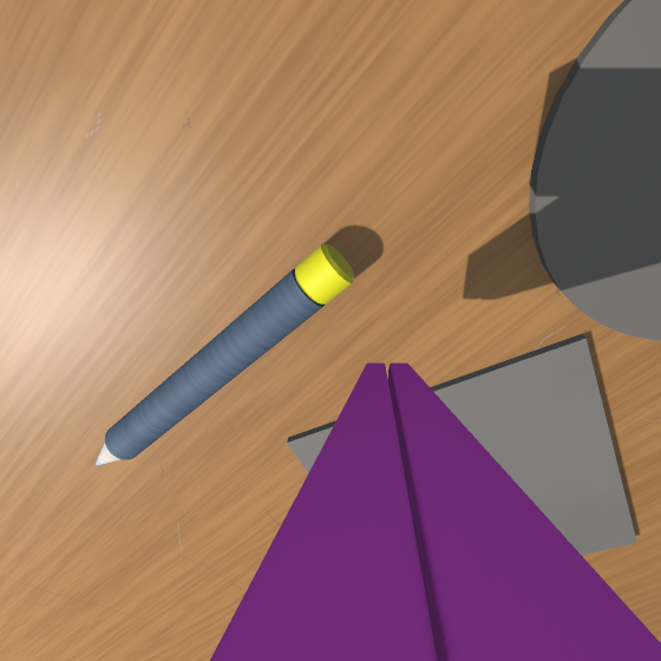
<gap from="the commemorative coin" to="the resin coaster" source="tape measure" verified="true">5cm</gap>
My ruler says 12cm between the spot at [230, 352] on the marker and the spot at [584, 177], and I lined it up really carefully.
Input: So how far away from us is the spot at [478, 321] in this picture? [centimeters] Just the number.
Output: 16
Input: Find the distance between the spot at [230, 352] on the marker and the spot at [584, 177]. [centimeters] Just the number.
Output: 12
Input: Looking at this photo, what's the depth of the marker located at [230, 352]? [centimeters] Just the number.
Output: 15
